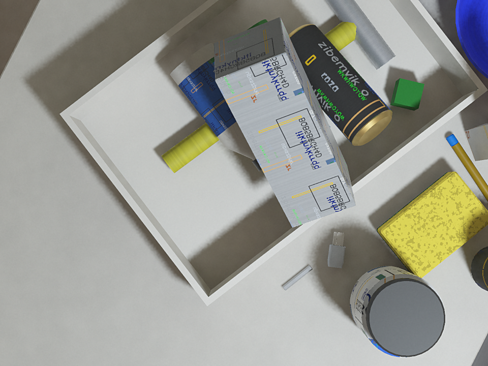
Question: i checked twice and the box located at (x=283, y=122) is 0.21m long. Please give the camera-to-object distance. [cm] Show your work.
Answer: Real size = 21.0 cm (given)
Opposite edges: (240, 32), (323, 216)
Size in the image = √((323 - 240)² + (216 - 32)²) = 202 px
Focal length ≈ 930 px
Distance = focal length · real size / size in the image = 930 · 21.0 / 202 = 96.7 cm
